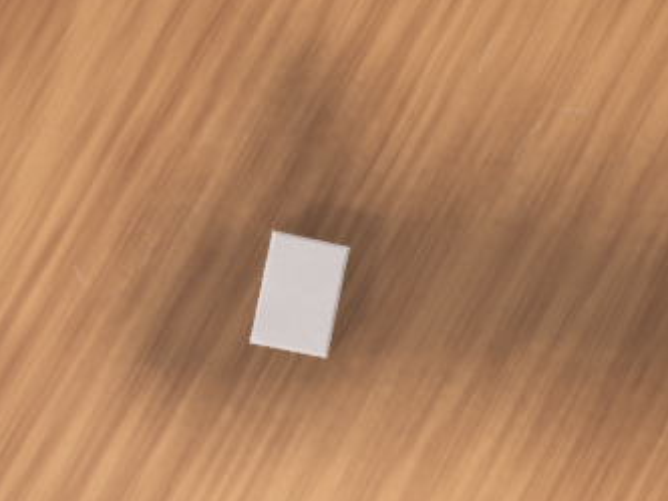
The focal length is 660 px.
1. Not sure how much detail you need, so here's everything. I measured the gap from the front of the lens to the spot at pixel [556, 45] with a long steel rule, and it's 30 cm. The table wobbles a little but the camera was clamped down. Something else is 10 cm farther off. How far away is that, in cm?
40 cm.
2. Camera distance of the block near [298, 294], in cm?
26.3 cm.
